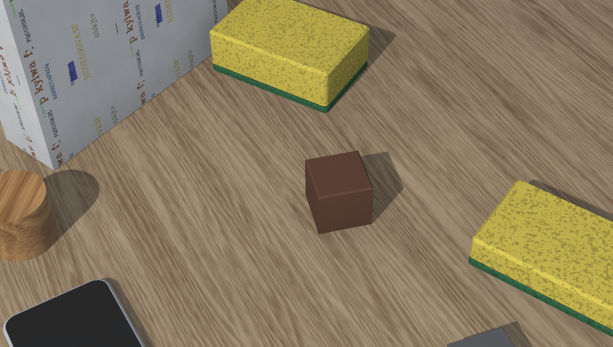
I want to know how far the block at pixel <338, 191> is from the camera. 60.6 cm.
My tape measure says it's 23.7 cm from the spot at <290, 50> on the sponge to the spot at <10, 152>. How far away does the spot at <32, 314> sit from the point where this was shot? 59.9 cm.
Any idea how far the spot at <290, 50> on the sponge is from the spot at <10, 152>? 23.7 cm.
